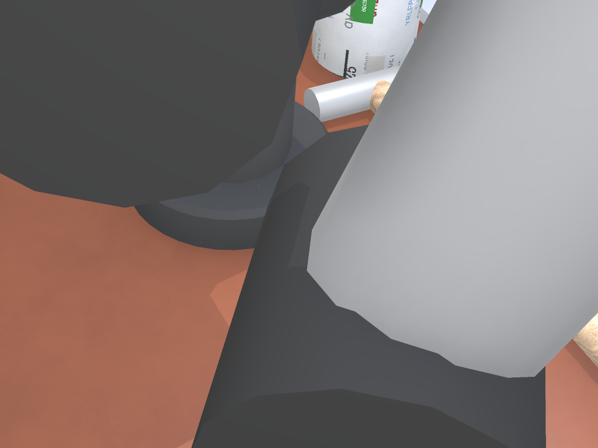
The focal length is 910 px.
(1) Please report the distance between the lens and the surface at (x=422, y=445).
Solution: 237 millimeters
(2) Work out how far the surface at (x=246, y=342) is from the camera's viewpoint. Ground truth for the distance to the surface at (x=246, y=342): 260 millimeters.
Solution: 260 millimeters
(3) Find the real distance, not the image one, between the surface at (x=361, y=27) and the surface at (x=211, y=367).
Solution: 302 millimeters
